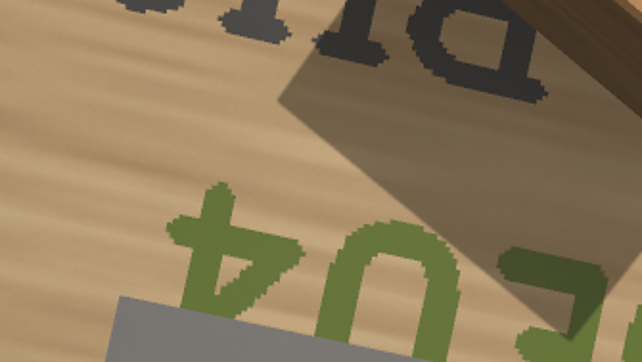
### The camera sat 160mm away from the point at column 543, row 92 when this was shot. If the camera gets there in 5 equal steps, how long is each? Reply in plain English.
It works out to 32mm.

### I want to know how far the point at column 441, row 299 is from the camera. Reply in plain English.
157mm.

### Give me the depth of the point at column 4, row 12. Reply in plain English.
It's 155mm away.

